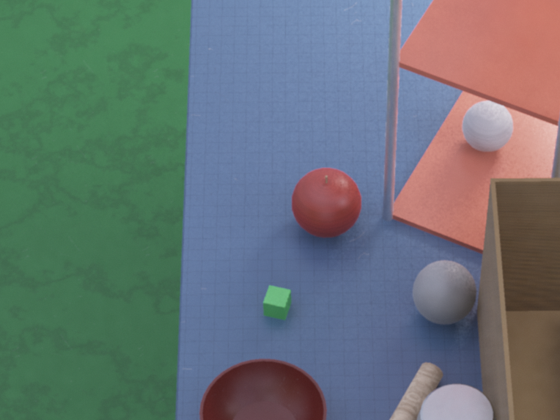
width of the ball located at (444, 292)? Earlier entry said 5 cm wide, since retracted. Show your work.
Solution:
Distance from the camera: about 203.6 cm
Edge pixels: (413, 292), (476, 292)
Size in the image = 476 - 413 = 63 px
Focal length: about 1970 px
True size = distance from the camera * size in the image / focal length = 203.6 * 63 / 1970 = 6.5 cm
